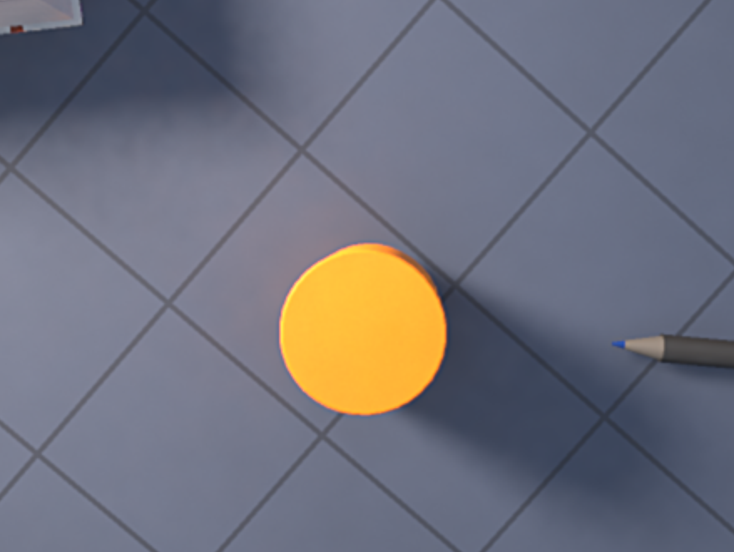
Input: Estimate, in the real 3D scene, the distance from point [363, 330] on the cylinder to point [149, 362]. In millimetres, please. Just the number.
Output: 73
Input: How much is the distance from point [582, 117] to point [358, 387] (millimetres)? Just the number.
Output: 96
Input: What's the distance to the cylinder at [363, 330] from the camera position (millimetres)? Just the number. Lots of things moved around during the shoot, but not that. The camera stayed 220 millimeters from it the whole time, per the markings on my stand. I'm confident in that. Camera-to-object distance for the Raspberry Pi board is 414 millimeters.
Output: 220
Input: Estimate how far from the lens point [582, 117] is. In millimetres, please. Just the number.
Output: 255
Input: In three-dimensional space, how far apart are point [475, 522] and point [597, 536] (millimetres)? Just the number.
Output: 34
